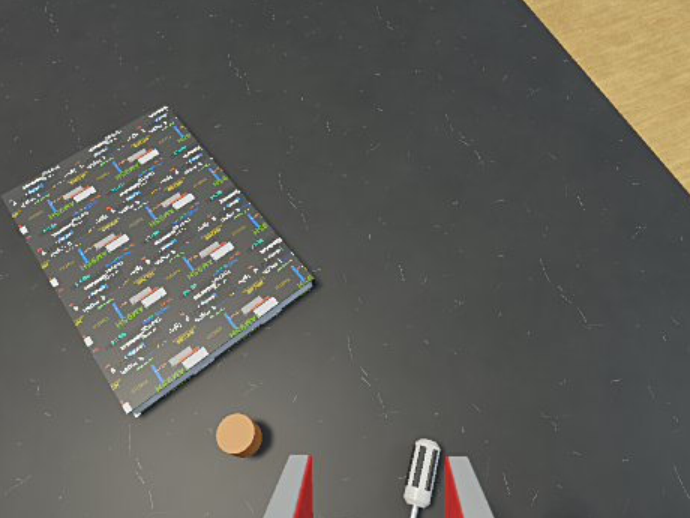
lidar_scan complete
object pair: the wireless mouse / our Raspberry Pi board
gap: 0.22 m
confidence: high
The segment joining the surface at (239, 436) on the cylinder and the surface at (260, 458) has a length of 0.03 m.
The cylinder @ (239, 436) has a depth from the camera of 0.34 m.
